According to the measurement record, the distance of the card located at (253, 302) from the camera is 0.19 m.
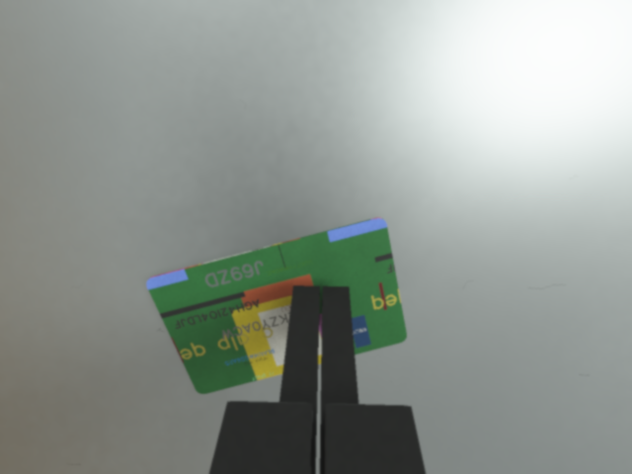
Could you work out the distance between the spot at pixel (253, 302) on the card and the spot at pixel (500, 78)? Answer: It comes to 0.15 m.
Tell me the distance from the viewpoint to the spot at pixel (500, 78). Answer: Depth: 0.163 m.
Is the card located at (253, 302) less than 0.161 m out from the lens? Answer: no
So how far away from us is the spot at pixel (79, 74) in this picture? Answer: The depth is 0.148 m.
